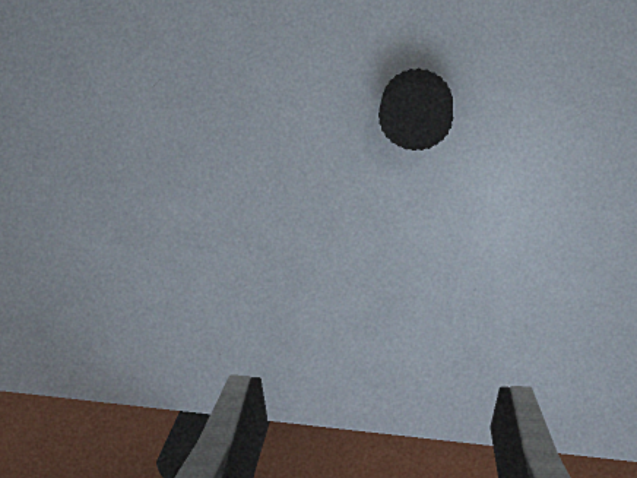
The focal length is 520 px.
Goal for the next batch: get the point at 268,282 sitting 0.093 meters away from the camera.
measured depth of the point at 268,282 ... 0.363 meters.
